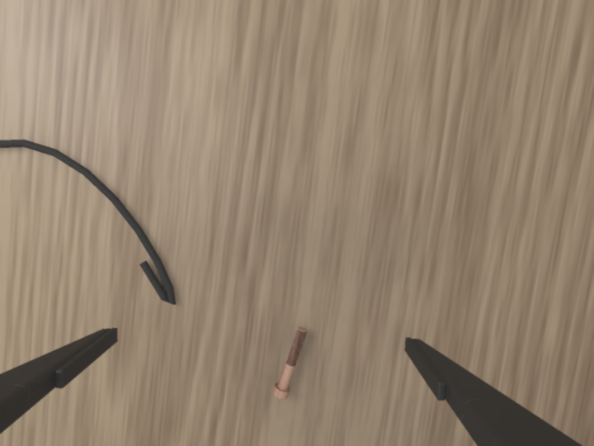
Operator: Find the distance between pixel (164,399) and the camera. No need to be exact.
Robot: It's about 7 inches away.
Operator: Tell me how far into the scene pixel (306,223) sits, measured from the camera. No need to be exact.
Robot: About 7 inches.
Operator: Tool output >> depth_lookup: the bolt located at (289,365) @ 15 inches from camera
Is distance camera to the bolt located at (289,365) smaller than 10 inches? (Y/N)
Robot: N
